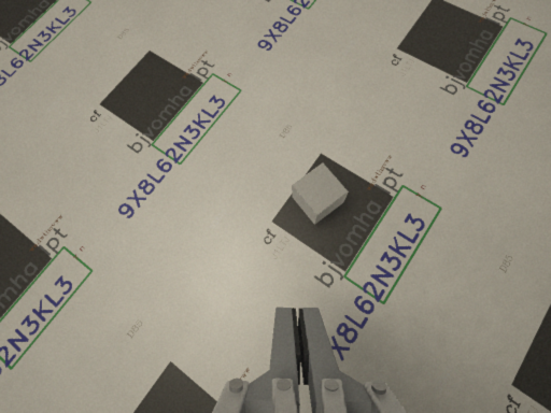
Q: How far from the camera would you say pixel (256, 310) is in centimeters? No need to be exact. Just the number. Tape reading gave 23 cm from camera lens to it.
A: 23
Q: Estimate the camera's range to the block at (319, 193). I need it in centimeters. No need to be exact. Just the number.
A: 22
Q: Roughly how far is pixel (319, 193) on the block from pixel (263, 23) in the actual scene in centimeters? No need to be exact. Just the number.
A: 19
